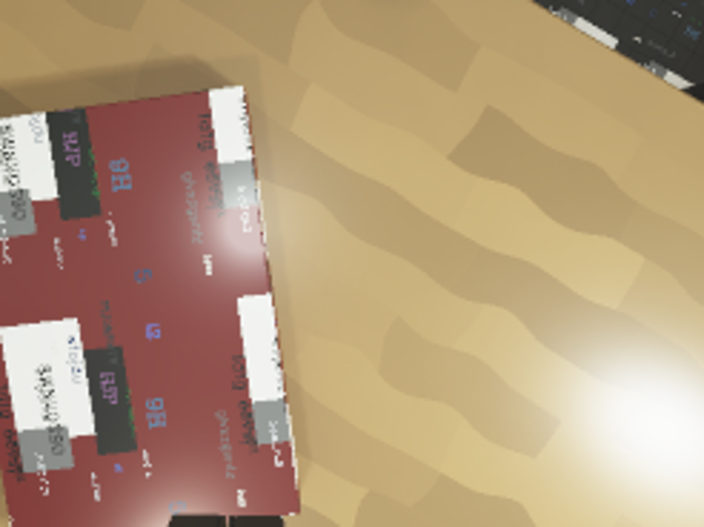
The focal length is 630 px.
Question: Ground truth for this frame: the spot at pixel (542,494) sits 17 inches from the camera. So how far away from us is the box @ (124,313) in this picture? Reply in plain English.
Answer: That's 14.3 inches.

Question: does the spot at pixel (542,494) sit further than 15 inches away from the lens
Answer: Yes

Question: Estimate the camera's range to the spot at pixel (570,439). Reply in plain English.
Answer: The camera is 16.9 inches from the spot at pixel (570,439).

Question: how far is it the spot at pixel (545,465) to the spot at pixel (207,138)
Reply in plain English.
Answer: Straight line: 11.8 inches.

